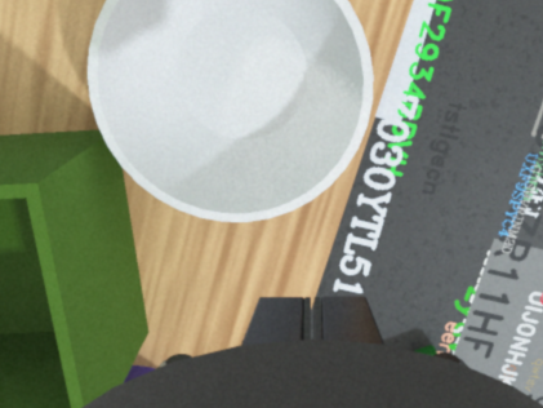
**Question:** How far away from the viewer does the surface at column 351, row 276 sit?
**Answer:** 10.5 inches

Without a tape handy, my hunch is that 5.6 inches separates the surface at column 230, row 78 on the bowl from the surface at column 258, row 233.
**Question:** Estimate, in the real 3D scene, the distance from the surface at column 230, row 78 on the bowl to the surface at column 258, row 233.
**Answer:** 2.4 inches

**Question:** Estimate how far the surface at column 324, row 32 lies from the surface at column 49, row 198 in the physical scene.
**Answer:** 4.1 inches

